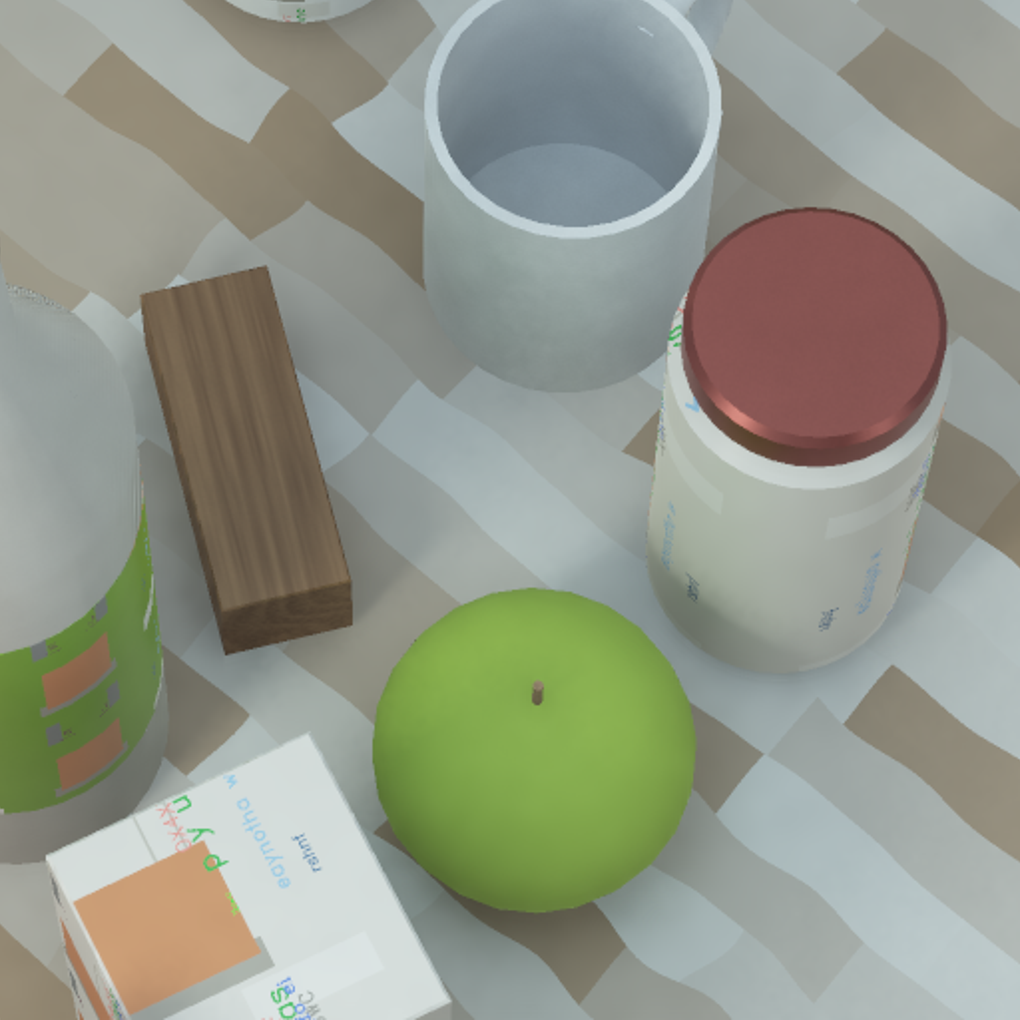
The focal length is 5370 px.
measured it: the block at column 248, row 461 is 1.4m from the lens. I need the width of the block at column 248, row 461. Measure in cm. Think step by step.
Distance from the camera ~ 140.0 cm (given)
Endpoints: (179, 477), (314, 442)
Size in pixels = sqrt((314 - 179)**2 + (477 - 442)**2) = 139 px
Actual size = distance from the camera * size in pixels / focal length = 140.0 * 139 / 5370 = 3.6 cm
